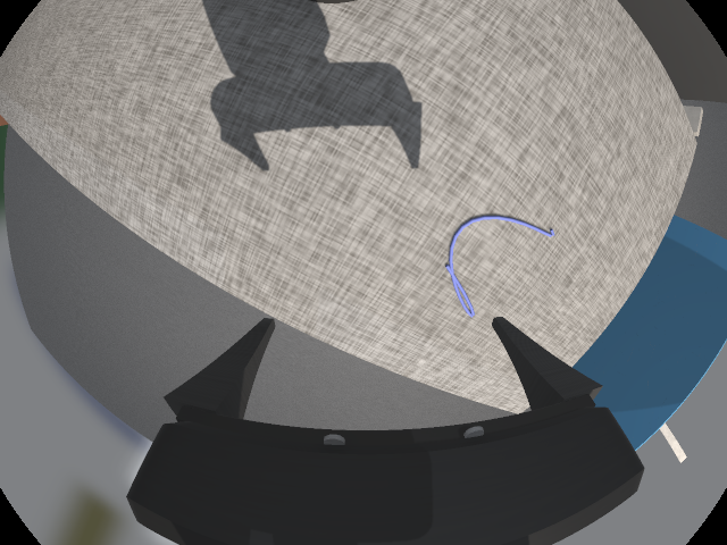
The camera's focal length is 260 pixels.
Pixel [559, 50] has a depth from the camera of 12.7 cm.
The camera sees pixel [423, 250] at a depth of 21.3 cm.
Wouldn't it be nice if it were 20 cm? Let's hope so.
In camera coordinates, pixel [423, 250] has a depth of 21.3 cm.
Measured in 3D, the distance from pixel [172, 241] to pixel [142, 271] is 157.3 cm.
